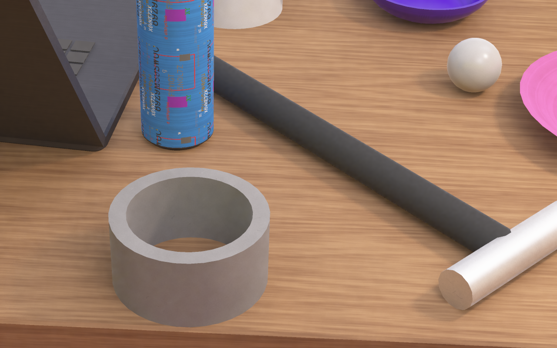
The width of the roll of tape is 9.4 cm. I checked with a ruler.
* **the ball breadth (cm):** 4.2
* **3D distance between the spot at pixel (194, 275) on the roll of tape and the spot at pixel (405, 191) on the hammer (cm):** 17.8
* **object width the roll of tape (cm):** 9.4
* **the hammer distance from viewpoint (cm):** 76.6
